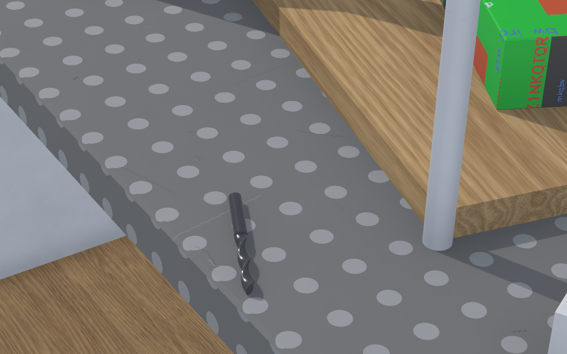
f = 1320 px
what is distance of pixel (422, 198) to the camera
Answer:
570 millimetres
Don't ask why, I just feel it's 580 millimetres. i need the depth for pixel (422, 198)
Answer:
570 millimetres
